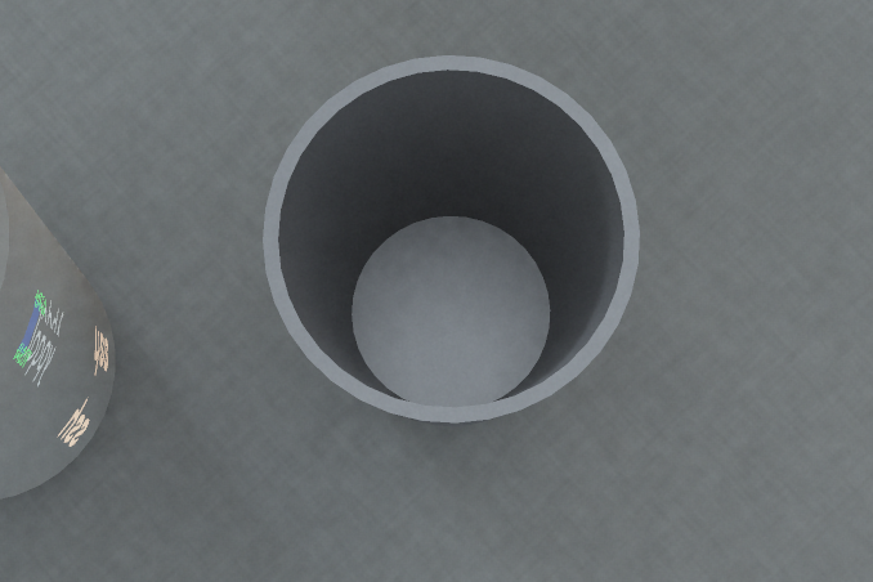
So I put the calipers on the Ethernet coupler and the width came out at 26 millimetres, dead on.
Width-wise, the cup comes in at 73 millimetres.
